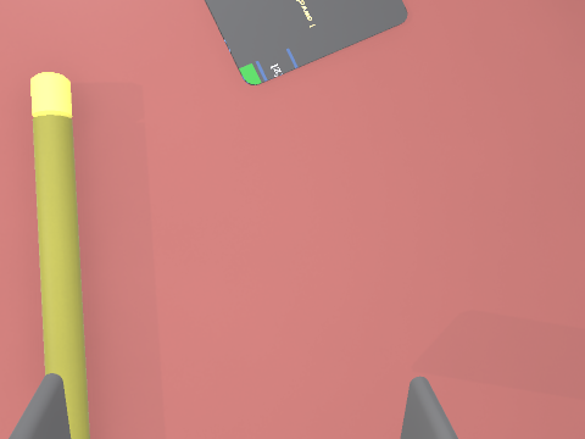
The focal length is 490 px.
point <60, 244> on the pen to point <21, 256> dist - 13mm
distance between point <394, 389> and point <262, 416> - 37mm
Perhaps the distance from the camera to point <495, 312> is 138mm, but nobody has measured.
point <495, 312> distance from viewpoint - 146mm
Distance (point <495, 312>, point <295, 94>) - 84mm
